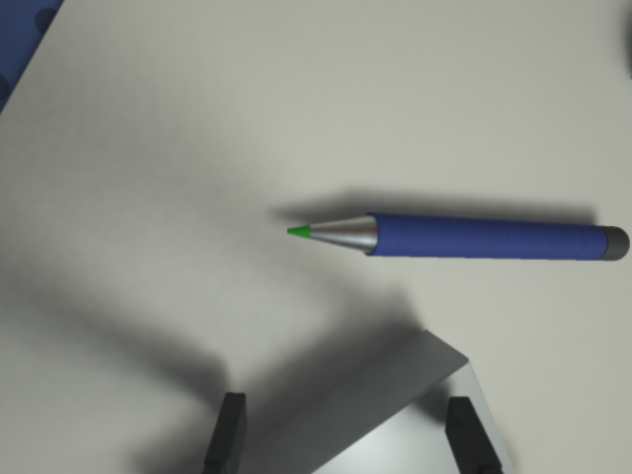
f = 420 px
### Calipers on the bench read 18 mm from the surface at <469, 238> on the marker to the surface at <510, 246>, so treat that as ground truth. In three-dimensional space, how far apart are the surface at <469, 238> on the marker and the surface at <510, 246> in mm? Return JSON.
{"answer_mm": 18}

